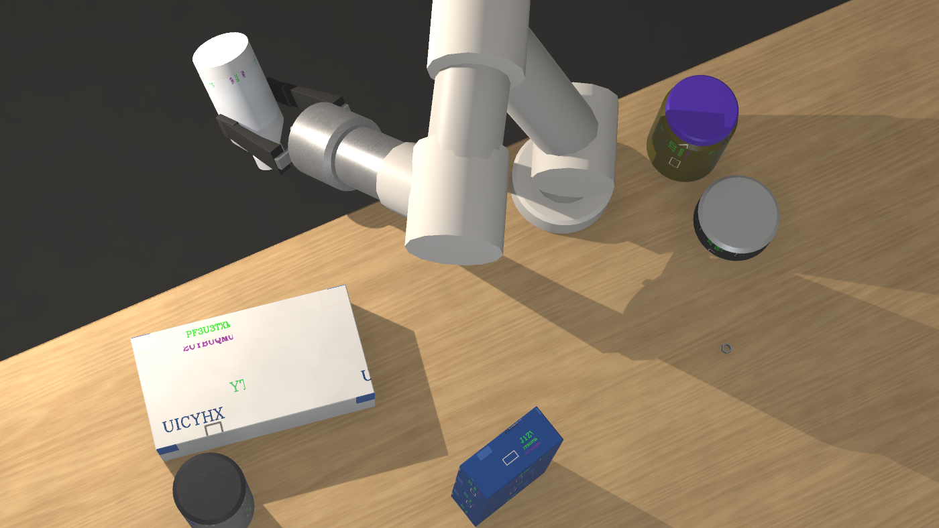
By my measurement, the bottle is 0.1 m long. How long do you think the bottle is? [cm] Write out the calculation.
True size ≈ 10.0 cm (given)
So the length is 10.0 cm.
